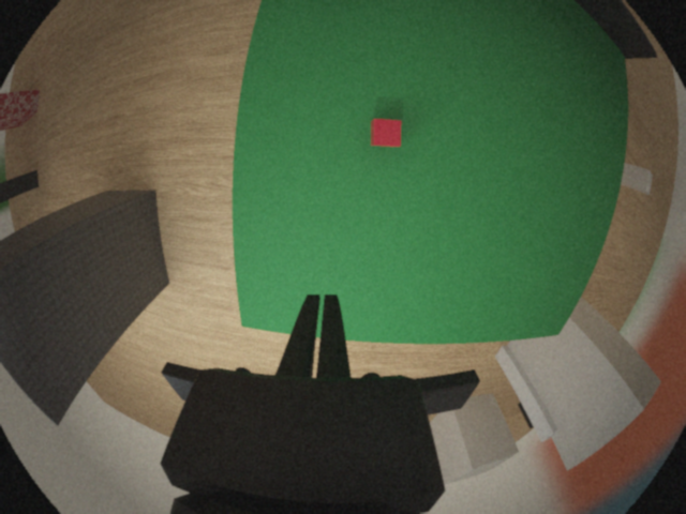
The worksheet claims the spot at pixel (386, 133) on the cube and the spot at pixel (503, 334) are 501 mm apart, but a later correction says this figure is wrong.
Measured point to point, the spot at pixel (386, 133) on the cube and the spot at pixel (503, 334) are 557 mm apart.
